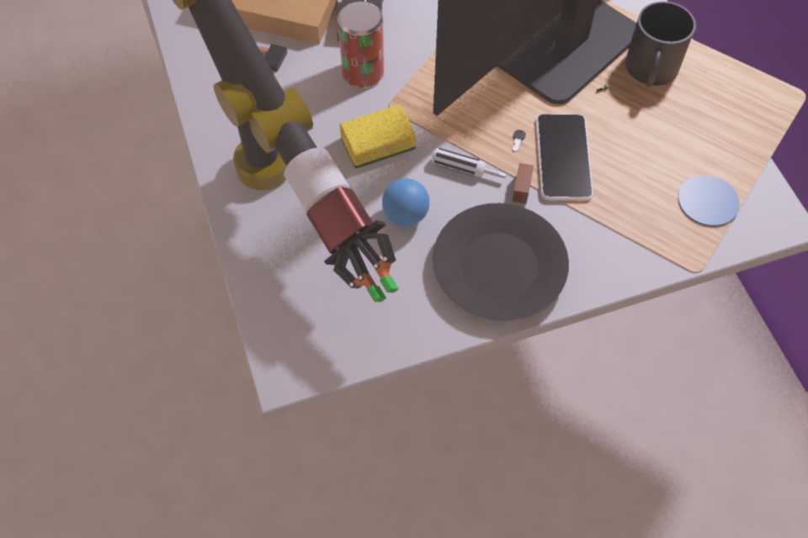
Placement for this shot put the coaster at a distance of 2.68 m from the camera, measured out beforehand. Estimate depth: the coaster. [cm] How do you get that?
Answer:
Distance ≈ 268.0 cm (from the question)
So the depth is 268.0 cm.
